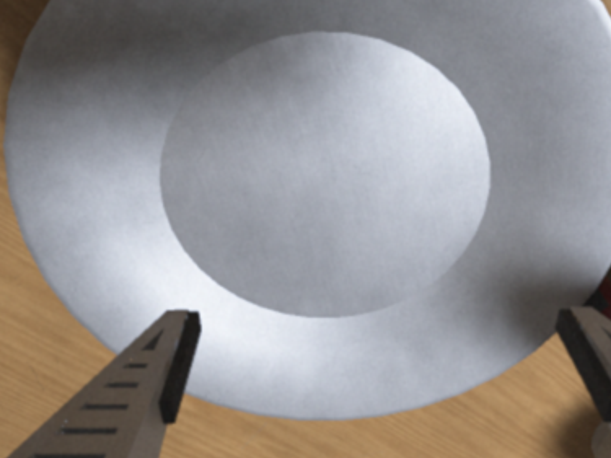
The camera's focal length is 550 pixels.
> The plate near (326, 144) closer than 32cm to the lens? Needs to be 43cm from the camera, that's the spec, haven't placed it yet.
Yes
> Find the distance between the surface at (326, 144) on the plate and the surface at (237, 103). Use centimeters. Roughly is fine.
Around 4cm.
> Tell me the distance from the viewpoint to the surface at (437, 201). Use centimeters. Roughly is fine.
Looks like 23cm.
